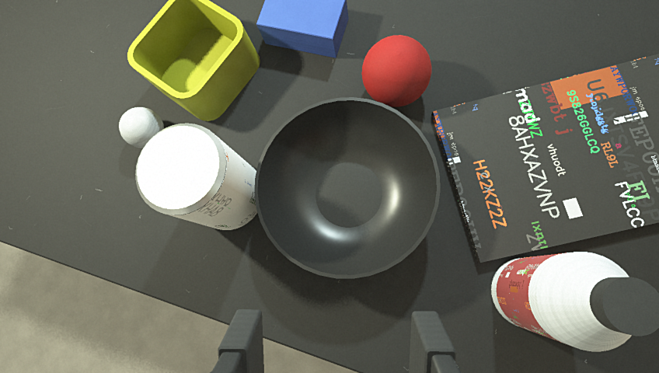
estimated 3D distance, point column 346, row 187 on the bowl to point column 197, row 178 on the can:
15 cm
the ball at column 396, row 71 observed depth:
34 cm
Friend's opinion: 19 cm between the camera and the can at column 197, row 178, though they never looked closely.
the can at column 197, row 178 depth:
29 cm
